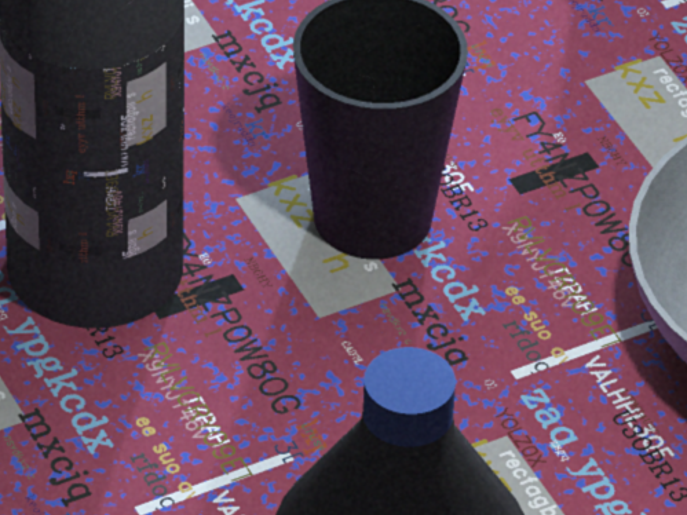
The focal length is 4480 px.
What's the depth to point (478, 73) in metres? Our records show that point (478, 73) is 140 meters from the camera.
It looks closer to 2.03 meters, so I'd double-check that 140 meters.
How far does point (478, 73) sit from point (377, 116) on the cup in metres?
0.17 meters.
